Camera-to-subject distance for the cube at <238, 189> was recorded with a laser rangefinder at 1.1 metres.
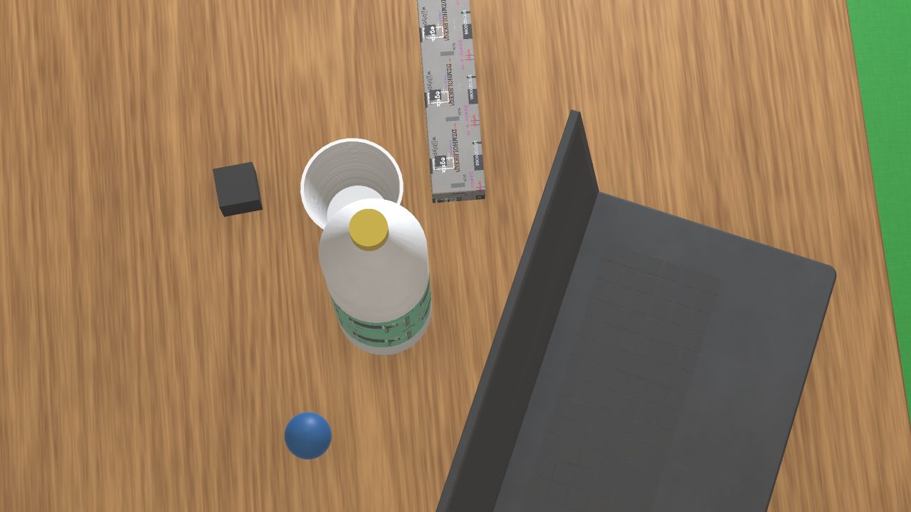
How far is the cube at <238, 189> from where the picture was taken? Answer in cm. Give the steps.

Depth = 110.0 cm, as given
Answer: 110.0 cm
